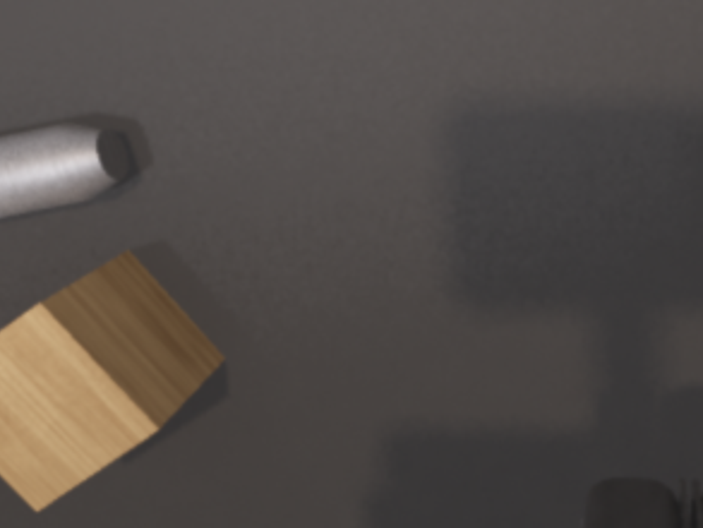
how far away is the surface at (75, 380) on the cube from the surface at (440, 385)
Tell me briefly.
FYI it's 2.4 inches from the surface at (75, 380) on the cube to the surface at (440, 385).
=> 2.4 inches
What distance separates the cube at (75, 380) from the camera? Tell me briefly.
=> 6.2 inches from the camera.
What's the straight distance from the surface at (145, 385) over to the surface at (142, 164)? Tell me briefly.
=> 1.6 inches
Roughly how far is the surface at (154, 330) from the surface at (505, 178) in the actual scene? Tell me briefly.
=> Straight line: 2.7 inches.
